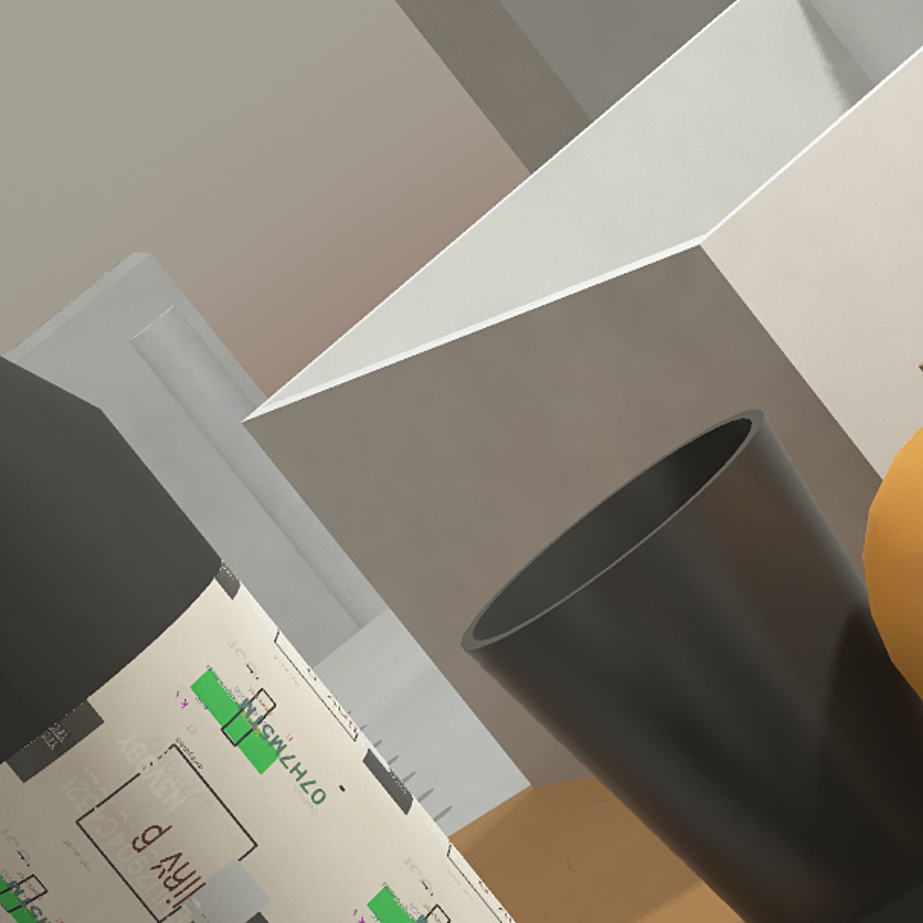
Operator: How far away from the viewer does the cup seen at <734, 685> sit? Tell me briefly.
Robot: Somewhere near 1.33 meters.
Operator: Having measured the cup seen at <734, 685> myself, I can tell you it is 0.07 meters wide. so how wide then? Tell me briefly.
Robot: No need to estimate: it's 0.07 meters.
